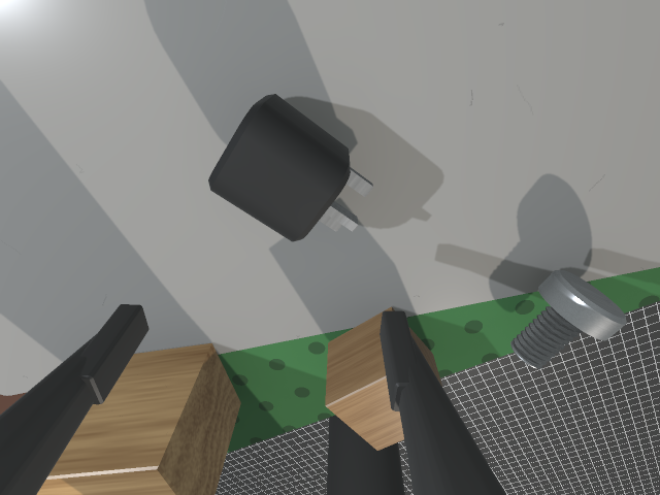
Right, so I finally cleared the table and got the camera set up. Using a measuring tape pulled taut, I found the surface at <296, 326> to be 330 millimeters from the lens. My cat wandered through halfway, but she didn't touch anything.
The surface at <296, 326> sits 330 millimeters from the camera.
